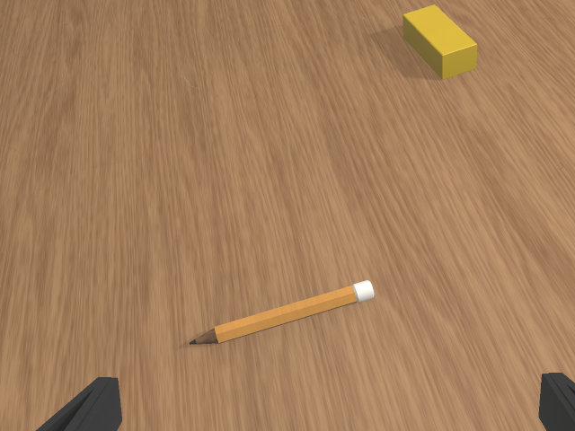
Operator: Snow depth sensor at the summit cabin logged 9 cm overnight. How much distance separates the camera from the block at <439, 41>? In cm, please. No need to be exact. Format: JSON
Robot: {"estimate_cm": 43}
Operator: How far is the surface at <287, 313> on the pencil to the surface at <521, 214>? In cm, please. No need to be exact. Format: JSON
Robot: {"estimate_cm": 14}
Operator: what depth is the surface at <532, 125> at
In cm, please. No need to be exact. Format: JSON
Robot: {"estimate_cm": 39}
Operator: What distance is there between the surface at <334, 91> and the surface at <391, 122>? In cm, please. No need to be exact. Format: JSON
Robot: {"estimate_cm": 5}
